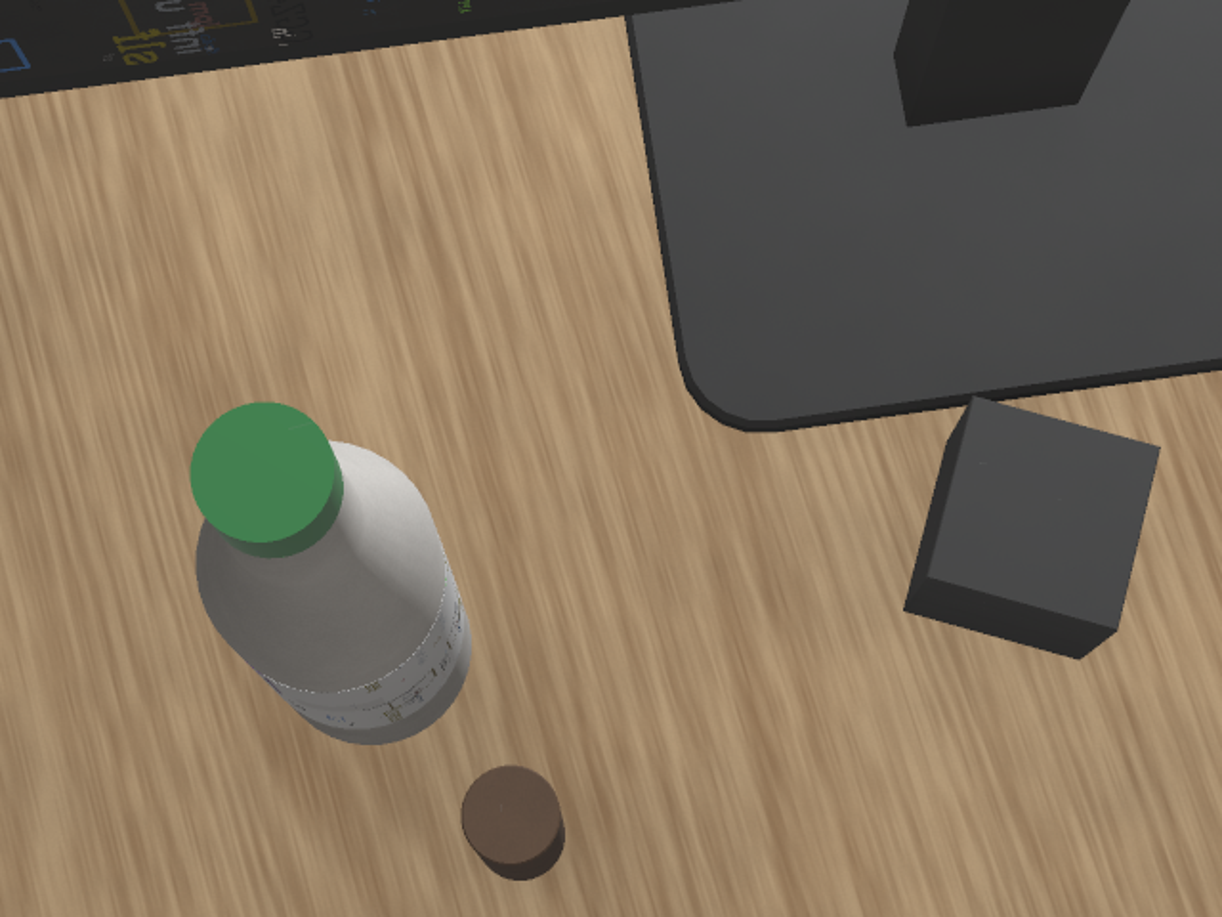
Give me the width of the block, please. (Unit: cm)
5.9 cm
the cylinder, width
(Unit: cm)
2.6 cm
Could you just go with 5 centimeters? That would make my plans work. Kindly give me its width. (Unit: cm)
2.6 cm
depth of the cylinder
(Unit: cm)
62.5 cm
